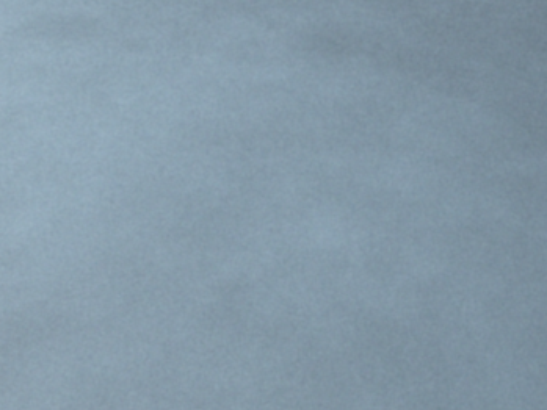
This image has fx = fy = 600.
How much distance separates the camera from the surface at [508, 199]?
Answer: About 0.219 meters
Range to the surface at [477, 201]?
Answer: About 0.219 meters
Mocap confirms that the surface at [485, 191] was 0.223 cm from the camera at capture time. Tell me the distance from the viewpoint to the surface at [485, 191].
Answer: That 0.223 cm doesn't fit this picture. I'd estimate 0.223 meters.
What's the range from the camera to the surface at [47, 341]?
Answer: About 0.178 meters
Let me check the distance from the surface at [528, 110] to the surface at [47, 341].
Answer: About 0.219 meters
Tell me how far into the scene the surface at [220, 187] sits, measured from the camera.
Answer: About 0.233 meters
